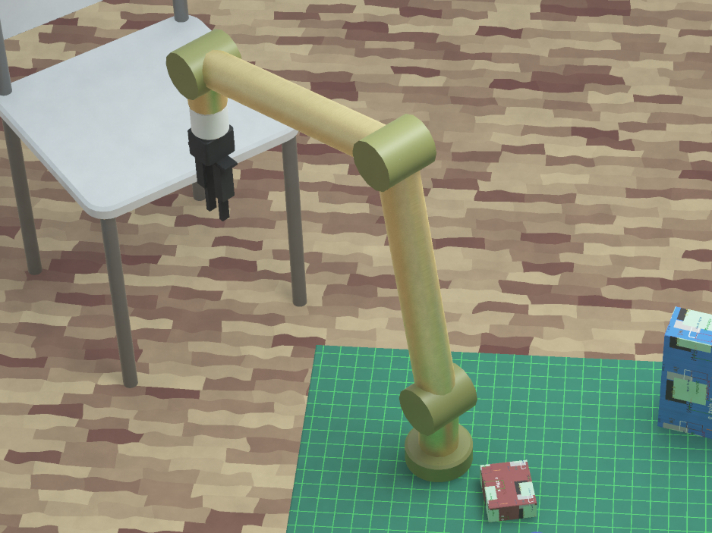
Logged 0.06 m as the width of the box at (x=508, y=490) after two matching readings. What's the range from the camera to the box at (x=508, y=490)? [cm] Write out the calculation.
Physical size: about 6.0 cm (your figure)
Edge pixels: (483, 493), (533, 488)
Size in the image = sqrt((533 - 483)^2 + (493 - 488)^2) = 50 px
Focal length: about 2470 px
Depth = focal length * physical size / size in the image = 2470 * 6.0 / 50 = 296.4 cm
